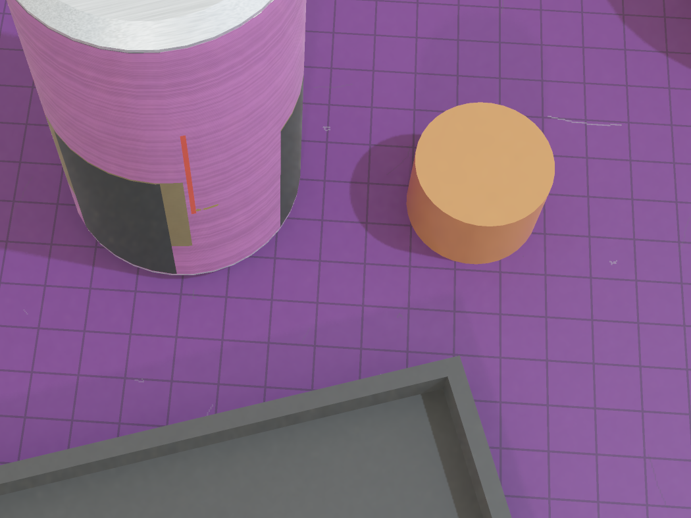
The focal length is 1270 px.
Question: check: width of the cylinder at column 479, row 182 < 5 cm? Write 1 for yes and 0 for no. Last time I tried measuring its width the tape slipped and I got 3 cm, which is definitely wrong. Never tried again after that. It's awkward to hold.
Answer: 1

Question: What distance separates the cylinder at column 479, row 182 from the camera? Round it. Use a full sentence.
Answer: Seen from the camera, the cylinder at column 479, row 182 lies at a depth of 34 cm.

